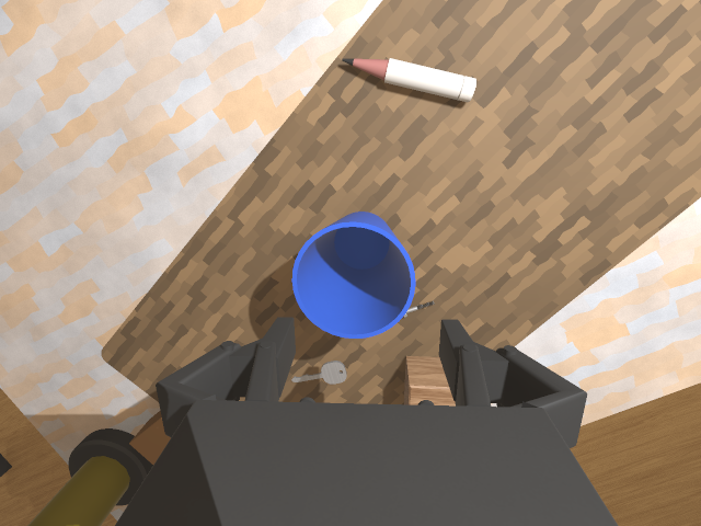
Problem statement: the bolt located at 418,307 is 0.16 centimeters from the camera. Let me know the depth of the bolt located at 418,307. I think there's been a mix-up: it looks like 35.6 centimeters, not 0.16 centimeters.
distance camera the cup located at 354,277 about 33.5 centimeters
